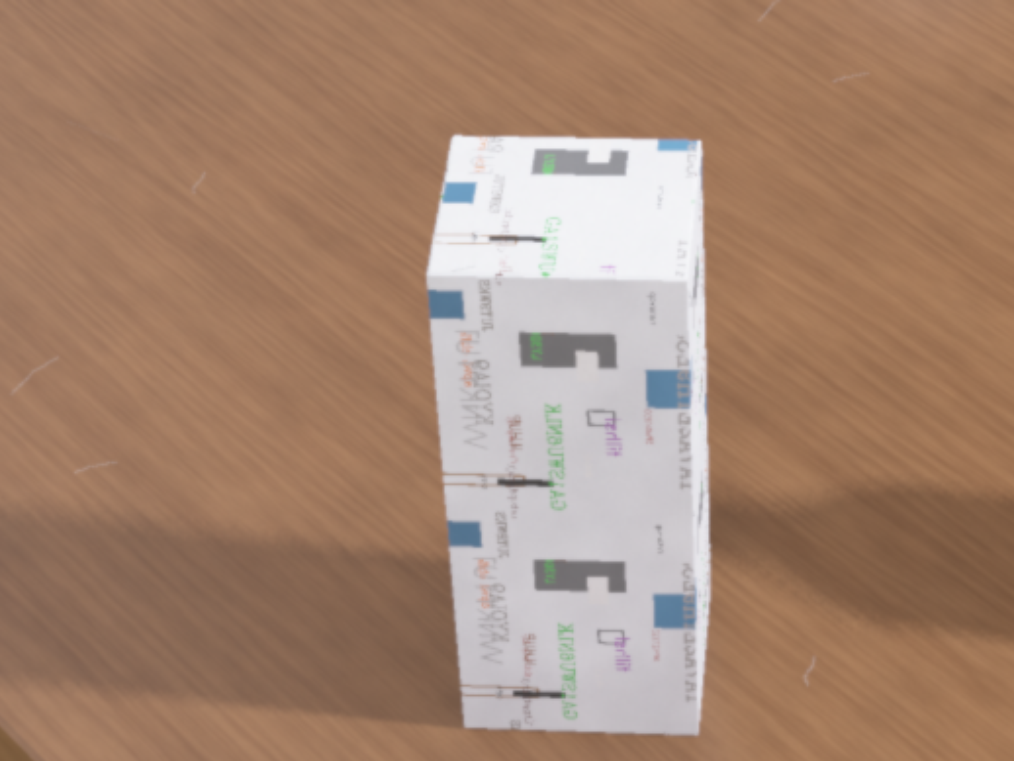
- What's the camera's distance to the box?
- about 1087 millimeters
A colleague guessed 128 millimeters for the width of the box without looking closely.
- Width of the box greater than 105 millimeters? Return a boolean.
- false
